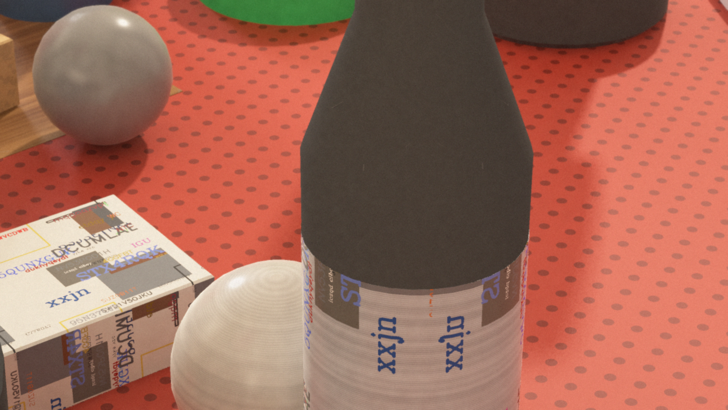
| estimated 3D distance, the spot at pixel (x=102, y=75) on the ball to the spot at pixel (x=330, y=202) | 28.7cm |
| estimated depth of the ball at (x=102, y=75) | 72.3cm |
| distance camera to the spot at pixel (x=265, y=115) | 78.3cm |
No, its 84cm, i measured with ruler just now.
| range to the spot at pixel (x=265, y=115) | 84cm |
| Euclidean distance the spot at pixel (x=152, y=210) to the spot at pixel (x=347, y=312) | 27.8cm |
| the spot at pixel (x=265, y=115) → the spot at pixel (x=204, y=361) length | 27.2cm |
